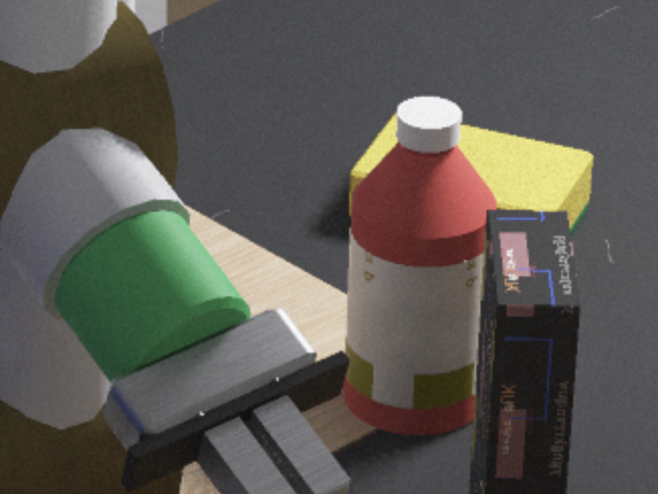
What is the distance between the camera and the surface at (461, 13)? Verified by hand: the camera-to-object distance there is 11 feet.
11 feet
